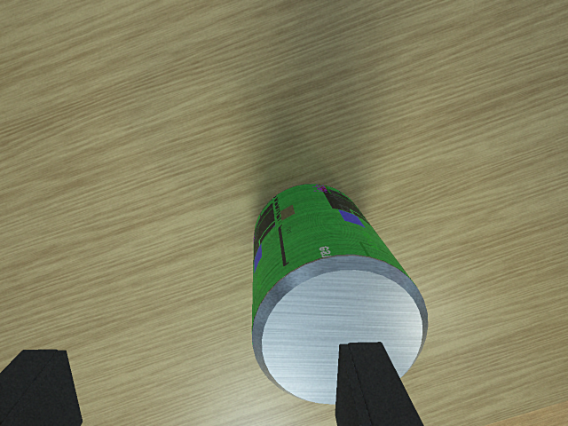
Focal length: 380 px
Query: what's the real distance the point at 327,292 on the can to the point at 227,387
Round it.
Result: Approximately 19 cm.
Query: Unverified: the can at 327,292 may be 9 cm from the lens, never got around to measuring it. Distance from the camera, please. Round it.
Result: 15 cm.
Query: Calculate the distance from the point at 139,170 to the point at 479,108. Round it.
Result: Looks like 21 cm.
